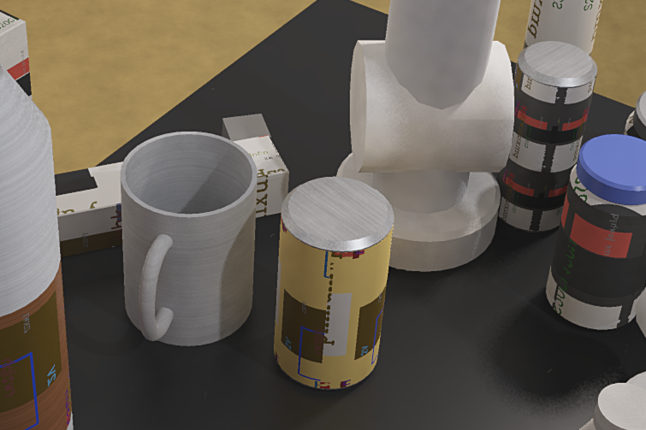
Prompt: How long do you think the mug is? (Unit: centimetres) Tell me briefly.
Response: 13.6 cm.

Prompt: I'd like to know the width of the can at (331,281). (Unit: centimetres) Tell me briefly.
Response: Just about 6.4 cm.

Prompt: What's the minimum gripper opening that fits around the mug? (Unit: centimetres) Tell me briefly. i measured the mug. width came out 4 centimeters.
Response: 4 cm wide.

